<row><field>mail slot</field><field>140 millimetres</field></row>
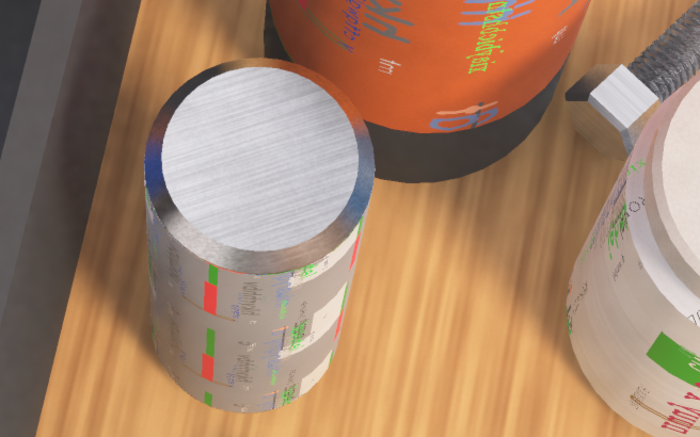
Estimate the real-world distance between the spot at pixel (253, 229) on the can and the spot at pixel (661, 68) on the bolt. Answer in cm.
18.9 centimeters
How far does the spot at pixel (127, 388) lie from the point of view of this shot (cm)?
65.1 centimeters
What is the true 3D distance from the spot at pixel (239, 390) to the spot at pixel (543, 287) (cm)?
9.9 centimeters
